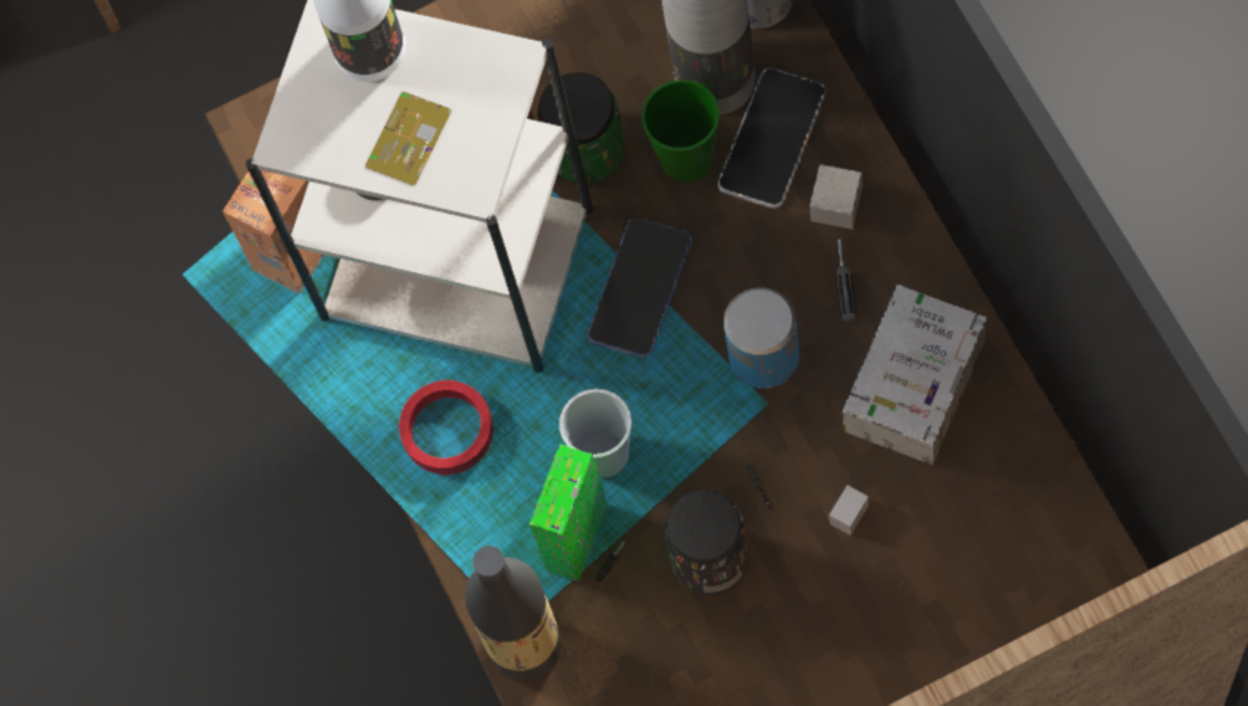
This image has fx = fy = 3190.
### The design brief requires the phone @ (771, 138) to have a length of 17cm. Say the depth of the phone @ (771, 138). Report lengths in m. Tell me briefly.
3.45 m from the camera.

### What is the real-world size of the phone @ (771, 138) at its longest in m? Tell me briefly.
around 0.15 m

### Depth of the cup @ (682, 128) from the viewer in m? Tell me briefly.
About 3.45 m from the camera.

